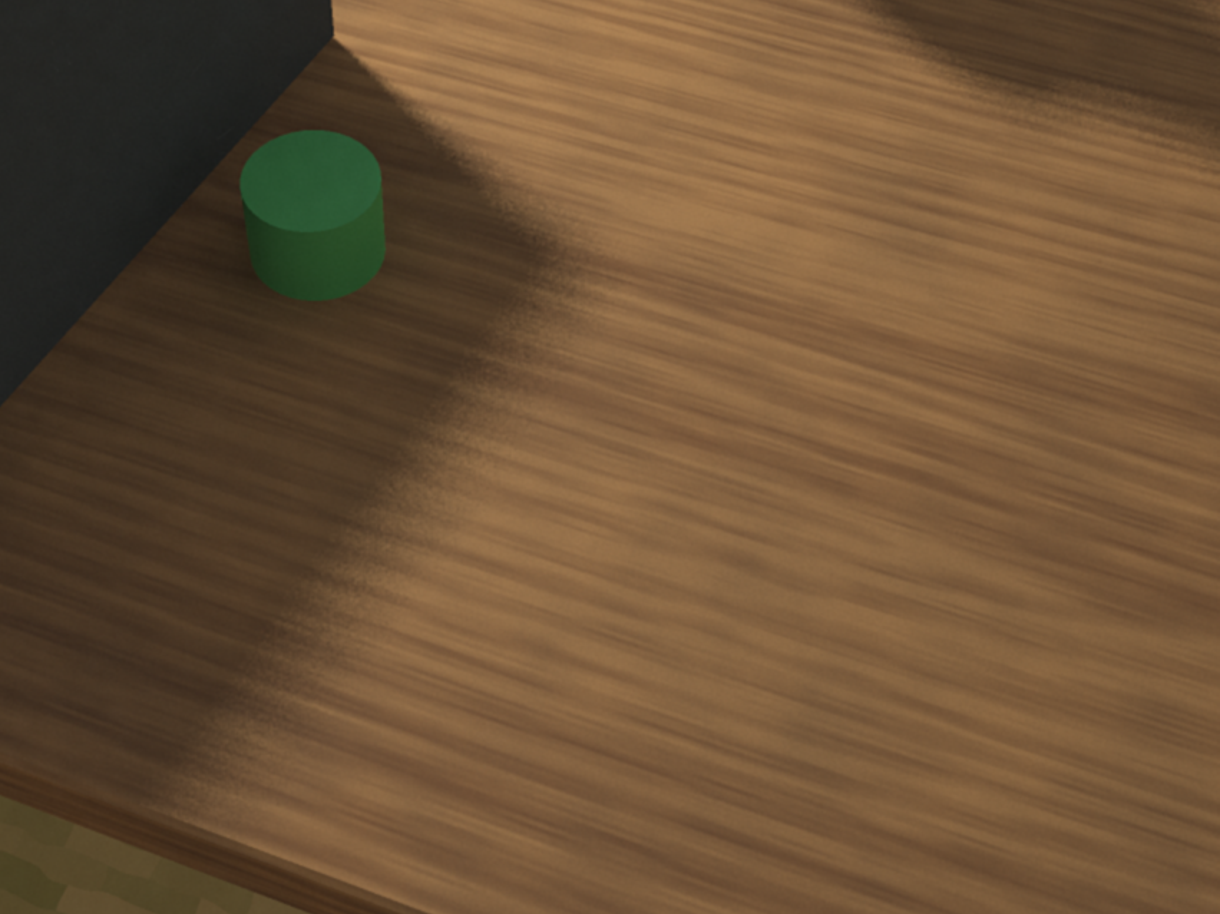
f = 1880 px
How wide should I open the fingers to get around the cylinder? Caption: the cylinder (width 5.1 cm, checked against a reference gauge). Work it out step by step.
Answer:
Real size = 5.1 cm (your figure)
No estimate is needed, so the answer is 5.1 cm.
